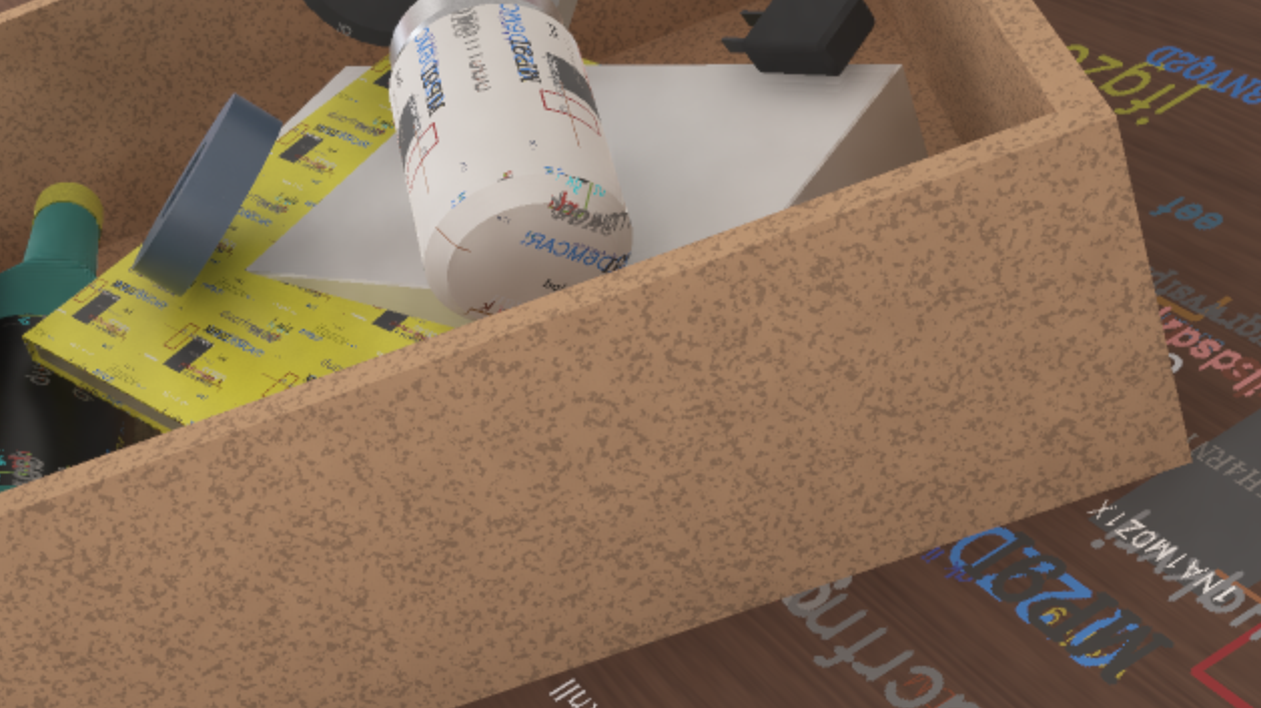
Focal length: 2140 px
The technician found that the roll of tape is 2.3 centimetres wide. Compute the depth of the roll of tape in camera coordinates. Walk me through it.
Physical size = 2.3 cm (as stated)
Edges: (179, 178), (236, 212)
Apparent size = sqrt((236 - 179)^2 + (212 - 178)^2) = 66 px
Depth = focal length * physical size / apparent size = 2140 * 2.3 / 66 = 74.6 cm
